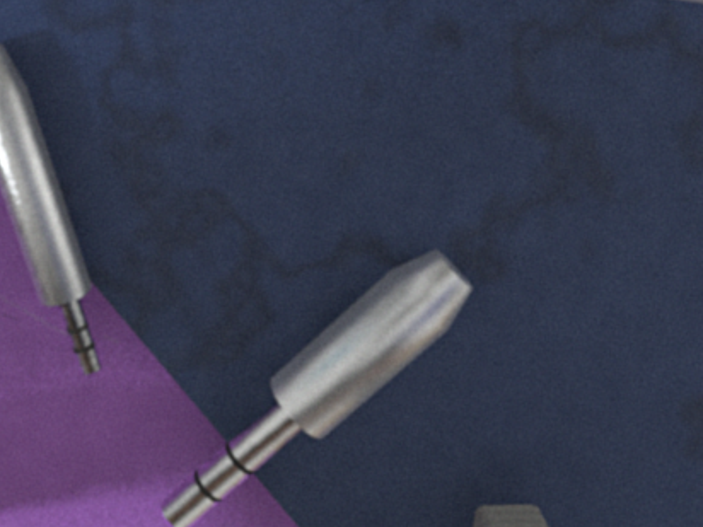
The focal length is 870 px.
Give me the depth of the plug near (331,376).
13.4 centimeters

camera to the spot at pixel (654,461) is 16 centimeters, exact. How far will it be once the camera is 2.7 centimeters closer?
13.3 centimeters

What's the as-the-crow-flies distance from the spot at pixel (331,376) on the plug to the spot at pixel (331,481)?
3 centimeters

